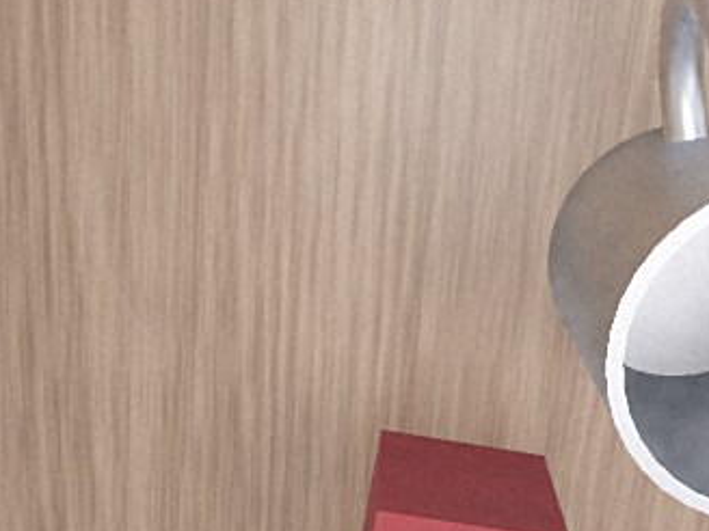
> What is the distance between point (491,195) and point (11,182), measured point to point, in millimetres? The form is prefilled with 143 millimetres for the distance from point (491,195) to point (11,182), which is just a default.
around 118 millimetres
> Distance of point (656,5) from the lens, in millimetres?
around 234 millimetres
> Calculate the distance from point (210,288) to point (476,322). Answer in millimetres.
around 68 millimetres
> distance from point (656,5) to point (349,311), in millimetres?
around 105 millimetres
